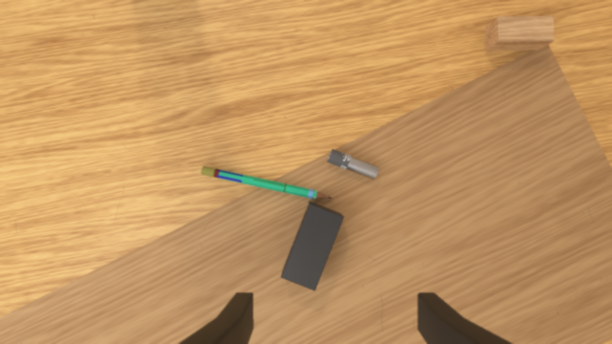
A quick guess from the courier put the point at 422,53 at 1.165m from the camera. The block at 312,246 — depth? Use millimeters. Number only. 348
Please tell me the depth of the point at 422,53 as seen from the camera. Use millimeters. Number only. 388
